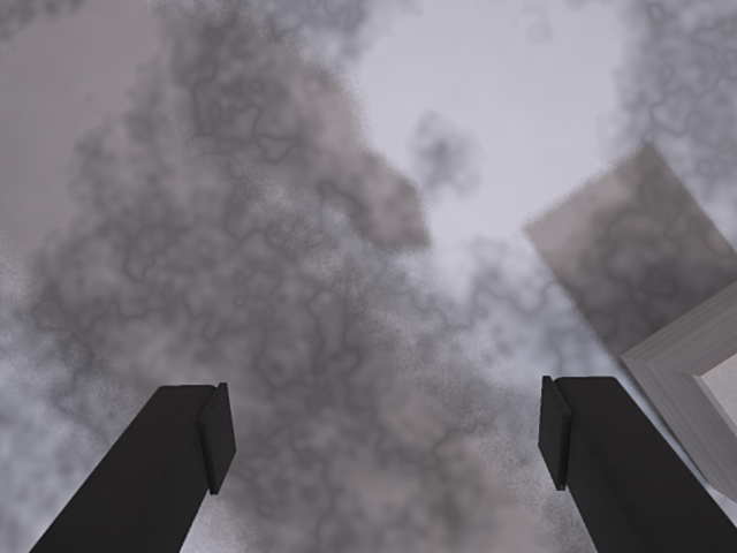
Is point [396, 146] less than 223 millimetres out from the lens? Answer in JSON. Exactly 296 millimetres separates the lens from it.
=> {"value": false}
